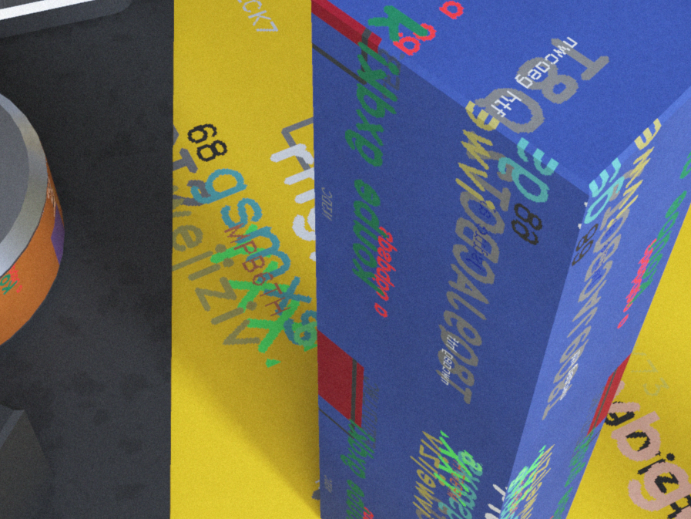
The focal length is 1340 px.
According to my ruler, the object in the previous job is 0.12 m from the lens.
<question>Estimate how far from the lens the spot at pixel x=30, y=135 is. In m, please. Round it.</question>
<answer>0.36</answer>
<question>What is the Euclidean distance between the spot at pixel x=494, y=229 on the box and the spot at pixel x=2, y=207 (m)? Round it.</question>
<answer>0.19</answer>
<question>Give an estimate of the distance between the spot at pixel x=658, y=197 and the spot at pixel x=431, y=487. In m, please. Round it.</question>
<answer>0.1</answer>
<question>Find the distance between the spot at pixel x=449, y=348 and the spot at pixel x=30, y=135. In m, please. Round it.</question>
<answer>0.18</answer>
